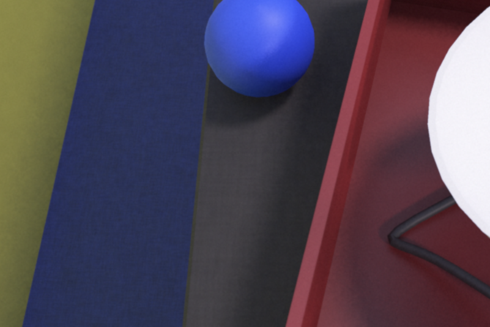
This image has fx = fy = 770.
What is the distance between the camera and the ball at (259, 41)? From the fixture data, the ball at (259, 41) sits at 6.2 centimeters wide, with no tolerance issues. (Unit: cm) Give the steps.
Real span = 6.2 cm (your figure)
Opposite edges: (220, 2), (298, 80)
Apparent span = sqrt((298 - 220)^2 + (80 - 2)^2) = 110 px
Depth = focal length * real span / apparent span = 770 * 6.2 / 110 = 43.4 cm
